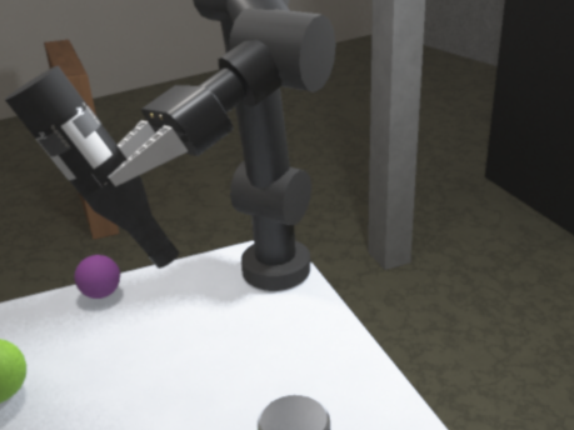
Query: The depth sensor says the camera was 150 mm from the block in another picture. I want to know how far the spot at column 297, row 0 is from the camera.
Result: 4543 mm
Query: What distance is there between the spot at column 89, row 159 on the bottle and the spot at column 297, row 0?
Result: 4106 mm
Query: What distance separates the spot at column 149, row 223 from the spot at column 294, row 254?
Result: 375 mm
